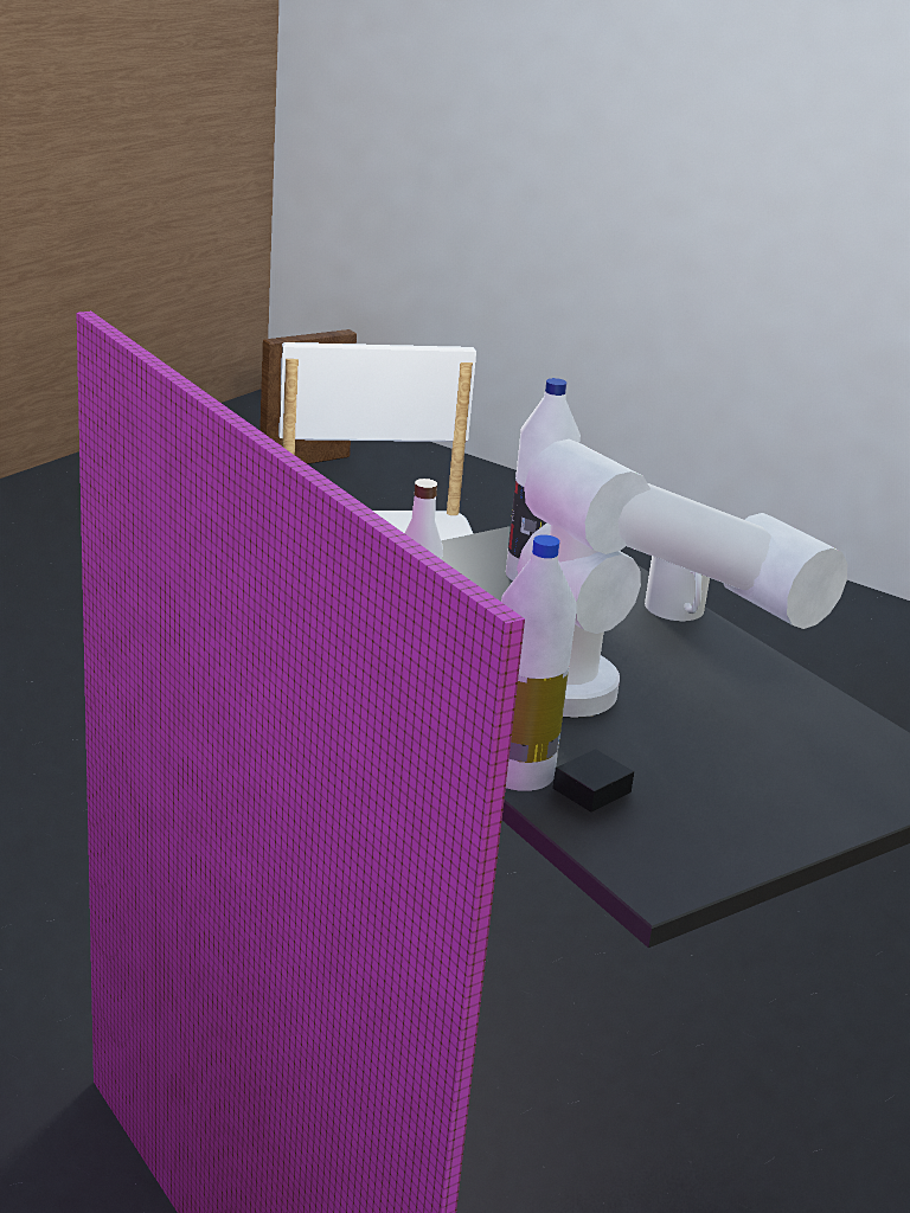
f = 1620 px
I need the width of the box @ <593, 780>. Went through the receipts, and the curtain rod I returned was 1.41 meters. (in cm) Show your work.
Depth ≈ 194.4 cm
Endpoints: (566, 763), (620, 797)
Apparent span = √((620 − 566)² + (797 − 763)²) = 64 px
True span = depth × apparent span / focal length = 194.4 × 64 / 1620 = 7.7 cm
